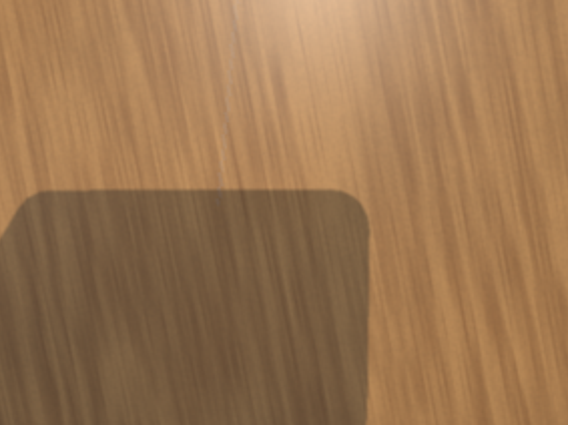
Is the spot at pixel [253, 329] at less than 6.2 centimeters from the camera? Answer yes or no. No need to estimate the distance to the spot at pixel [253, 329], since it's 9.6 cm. No.
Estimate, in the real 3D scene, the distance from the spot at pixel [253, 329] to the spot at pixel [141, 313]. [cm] 1.5 centimeters.
